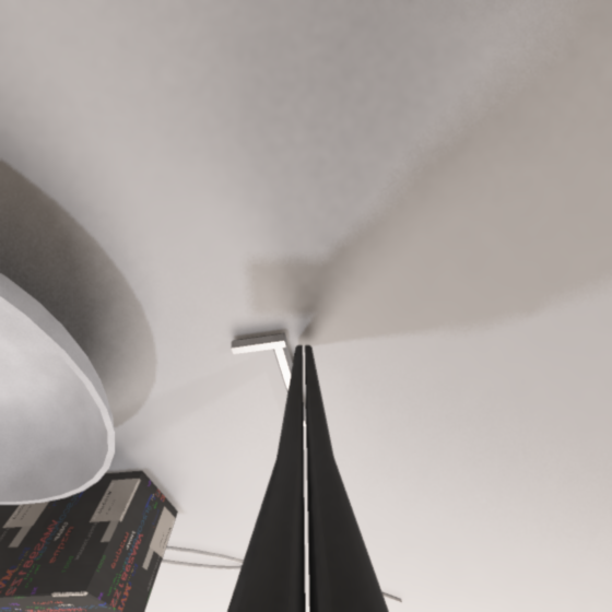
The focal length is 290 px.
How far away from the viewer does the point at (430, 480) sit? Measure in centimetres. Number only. 22.1
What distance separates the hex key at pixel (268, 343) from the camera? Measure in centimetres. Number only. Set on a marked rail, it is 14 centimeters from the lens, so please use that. 14
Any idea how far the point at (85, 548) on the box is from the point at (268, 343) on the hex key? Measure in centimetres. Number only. 17.8
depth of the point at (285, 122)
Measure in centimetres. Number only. 9.7
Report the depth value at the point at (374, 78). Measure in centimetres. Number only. 9
